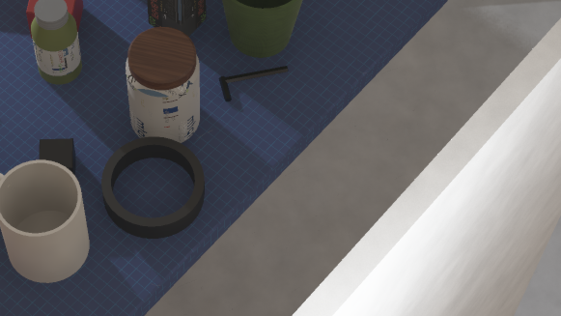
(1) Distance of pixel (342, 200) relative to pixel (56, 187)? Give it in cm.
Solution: 107.6
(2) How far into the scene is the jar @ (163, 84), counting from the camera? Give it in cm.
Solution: 119.5
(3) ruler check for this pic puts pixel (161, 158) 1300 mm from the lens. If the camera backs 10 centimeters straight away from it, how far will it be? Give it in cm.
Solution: 140
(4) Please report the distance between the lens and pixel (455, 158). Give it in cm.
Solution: 97.2
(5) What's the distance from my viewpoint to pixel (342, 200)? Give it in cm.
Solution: 227.2
